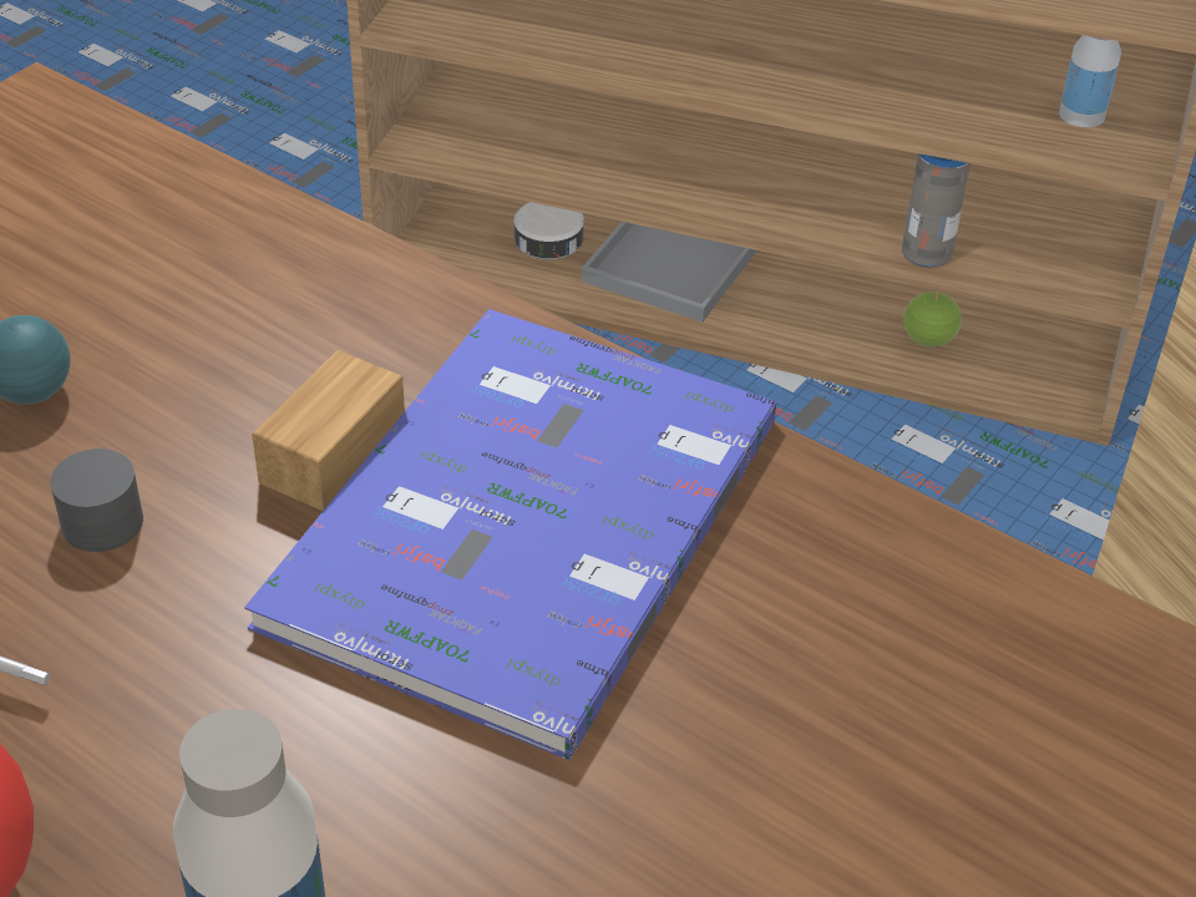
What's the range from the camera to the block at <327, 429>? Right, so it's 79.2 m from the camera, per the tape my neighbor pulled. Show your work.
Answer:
79.2 m can't be right, so I'll go by the picture.
True span ≈ 4.2 cm
Edges: (289, 396), (365, 458)
Span in the image = √((365 − 289)² + (458 − 396)²) = 98 px
Focal length ≈ 1870 px
Depth = focal length × true span ÷ span in the image = 1870 × 4.2 ÷ 98 = 80.1 cm
